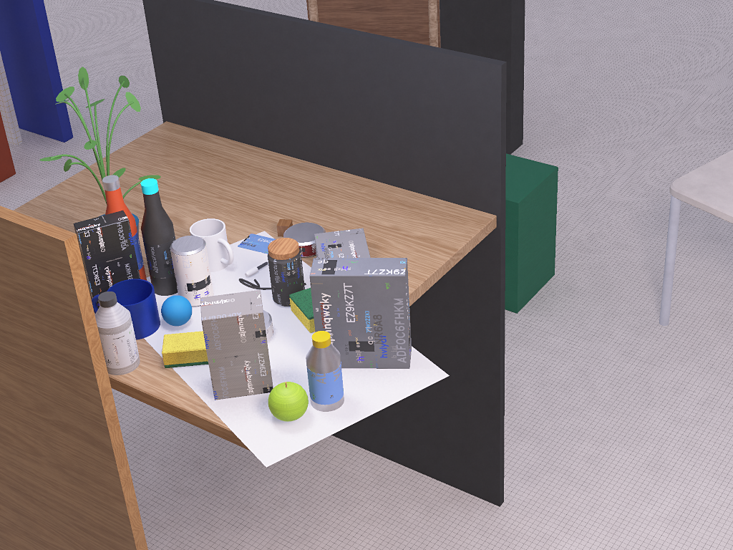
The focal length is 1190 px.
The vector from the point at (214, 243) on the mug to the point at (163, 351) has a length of 0.31 m.
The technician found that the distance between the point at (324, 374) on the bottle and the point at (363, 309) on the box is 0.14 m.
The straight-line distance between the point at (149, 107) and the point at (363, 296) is 3.28 m.
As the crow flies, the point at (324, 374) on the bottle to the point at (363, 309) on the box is 0.14 m.
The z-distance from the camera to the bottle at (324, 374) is 1.98 m.
